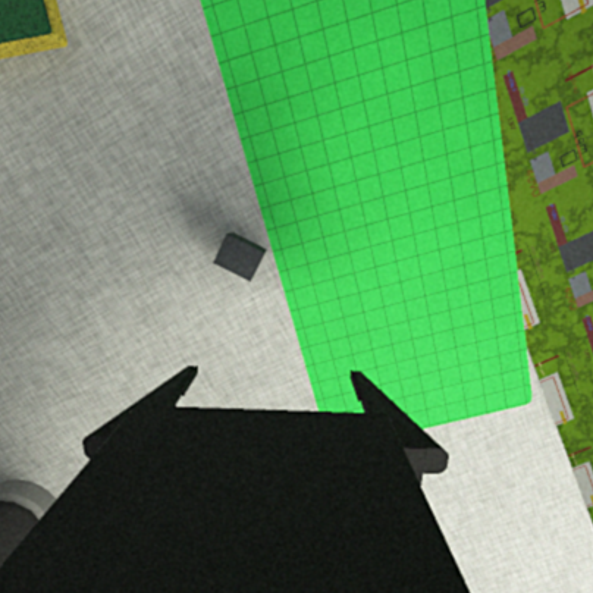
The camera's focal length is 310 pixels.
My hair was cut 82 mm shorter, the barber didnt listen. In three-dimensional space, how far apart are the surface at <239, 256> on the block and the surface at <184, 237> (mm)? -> 68
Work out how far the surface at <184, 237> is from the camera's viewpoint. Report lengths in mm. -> 282
